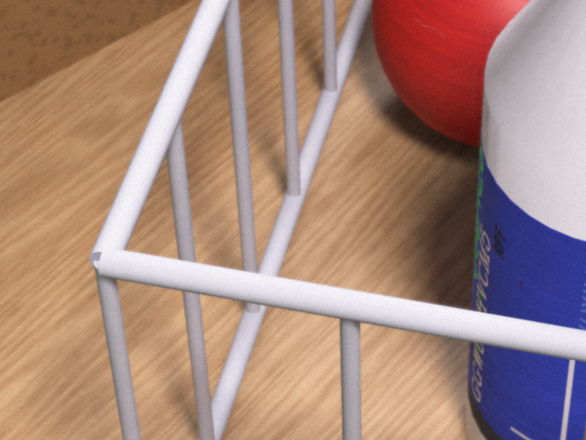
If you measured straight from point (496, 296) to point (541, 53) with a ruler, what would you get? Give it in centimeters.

The distance is about 7.1 cm.

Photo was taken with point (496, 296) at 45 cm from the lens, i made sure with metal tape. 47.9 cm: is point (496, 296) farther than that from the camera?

No

